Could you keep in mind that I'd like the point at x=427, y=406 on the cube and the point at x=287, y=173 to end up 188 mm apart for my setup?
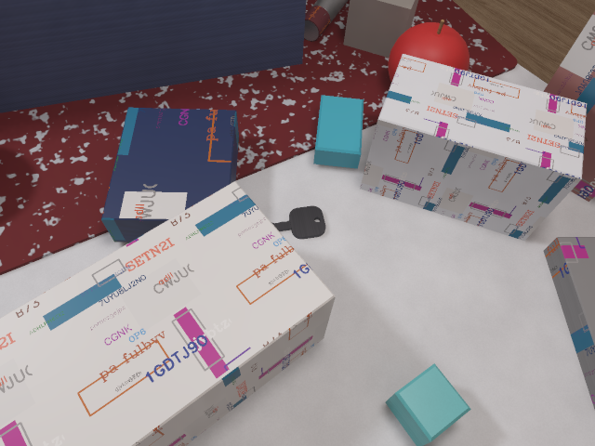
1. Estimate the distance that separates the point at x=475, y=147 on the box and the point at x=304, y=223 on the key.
116 mm
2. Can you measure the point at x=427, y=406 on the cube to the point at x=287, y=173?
181 mm
